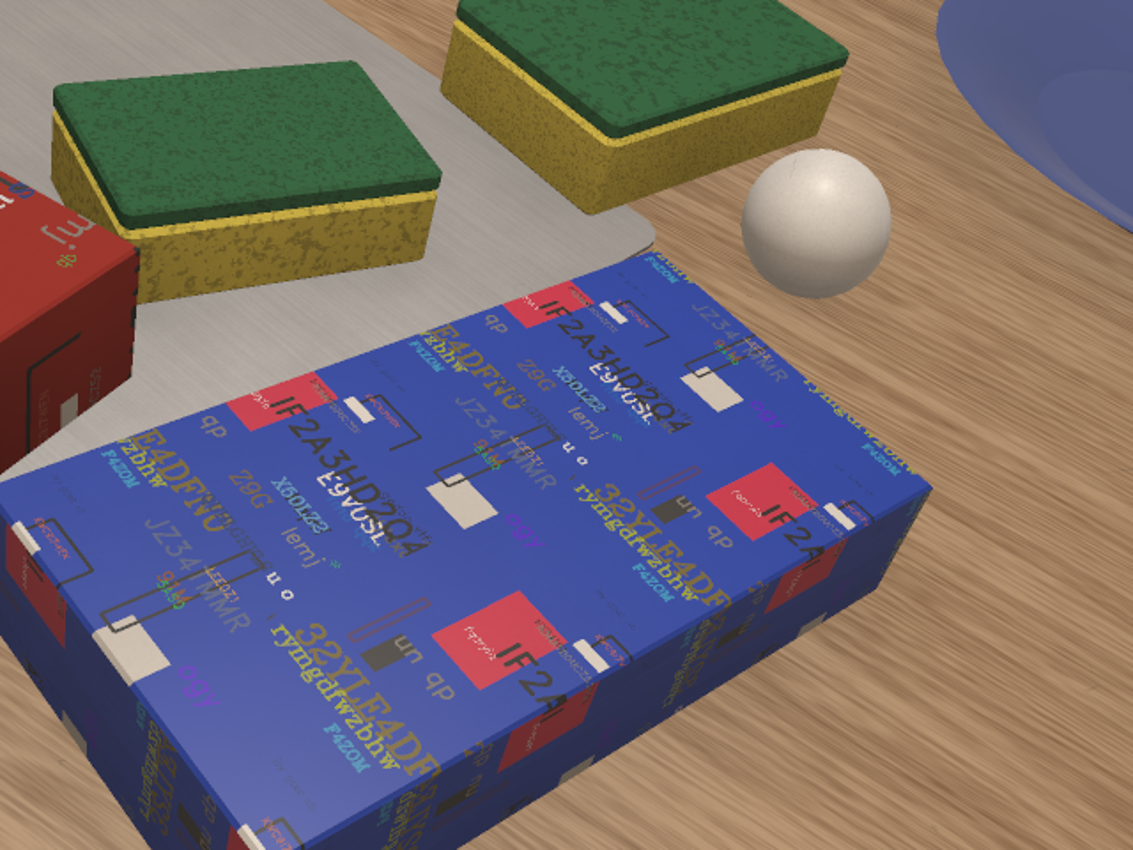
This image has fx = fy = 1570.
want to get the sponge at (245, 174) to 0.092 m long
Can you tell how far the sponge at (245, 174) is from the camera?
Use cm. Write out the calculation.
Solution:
Actual size ≈ 9.7 cm
Edge pixels: (60, 197), (438, 166)
Size in the image = √((438 - 60)² + (197 - 166)²) = 379 px
Distance from the camera = focal length · actual size / size in the image = 1570 · 9.7 / 379 = 40.2 cm
